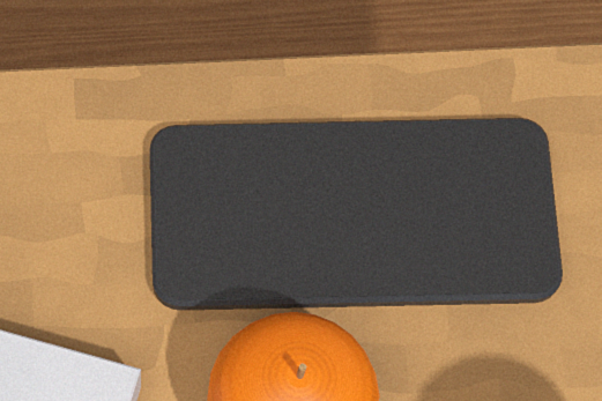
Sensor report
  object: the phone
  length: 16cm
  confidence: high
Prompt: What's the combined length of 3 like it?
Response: 48cm.

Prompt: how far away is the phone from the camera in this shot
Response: 60.2cm.

